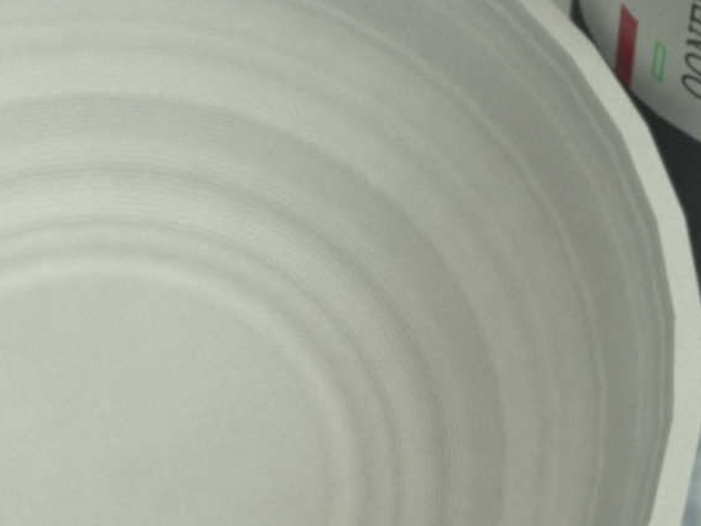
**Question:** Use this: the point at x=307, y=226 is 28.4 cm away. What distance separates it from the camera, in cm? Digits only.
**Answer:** 28.4

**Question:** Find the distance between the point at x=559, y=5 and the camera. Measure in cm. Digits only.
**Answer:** 31.3

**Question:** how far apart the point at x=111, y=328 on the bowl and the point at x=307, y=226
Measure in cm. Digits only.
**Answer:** 2.8

